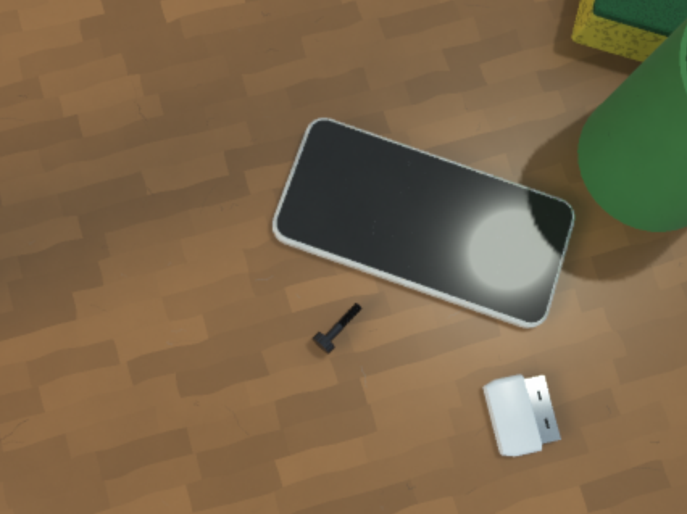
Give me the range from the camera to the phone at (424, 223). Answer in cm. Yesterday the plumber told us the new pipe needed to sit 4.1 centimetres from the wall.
43.6
